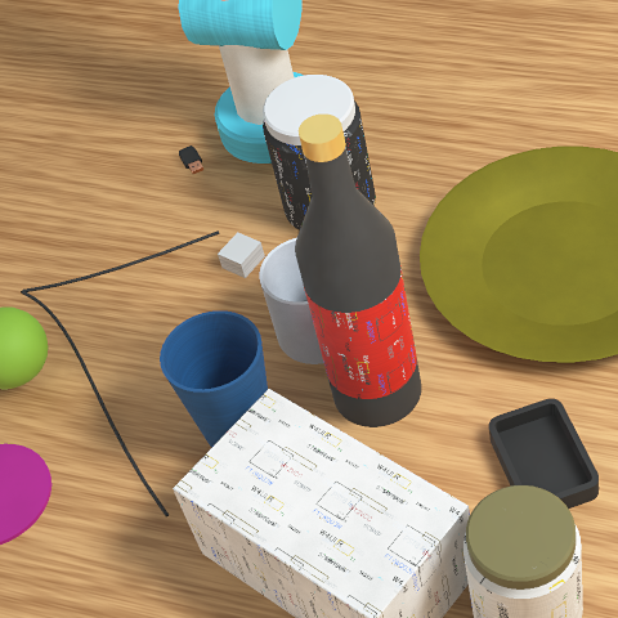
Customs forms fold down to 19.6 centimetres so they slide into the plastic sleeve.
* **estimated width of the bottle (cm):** 7.3
